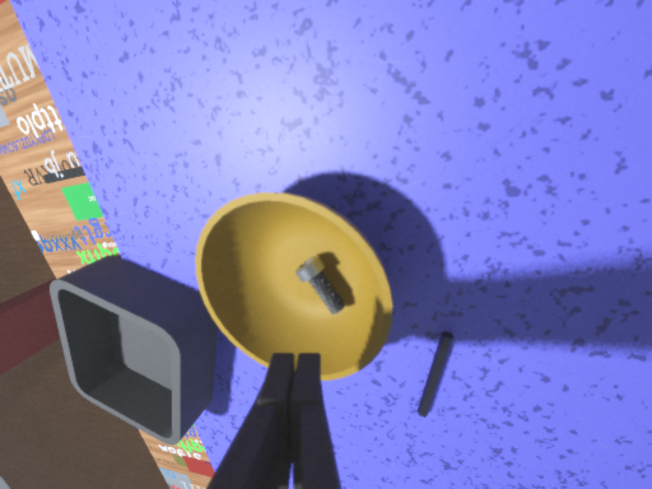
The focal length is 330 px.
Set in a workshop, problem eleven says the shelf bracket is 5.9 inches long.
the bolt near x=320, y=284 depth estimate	5.5 inches.
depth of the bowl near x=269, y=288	6.3 inches.
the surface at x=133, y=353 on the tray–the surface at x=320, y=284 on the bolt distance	6.7 inches.
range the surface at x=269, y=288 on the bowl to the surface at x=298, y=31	4.2 inches.
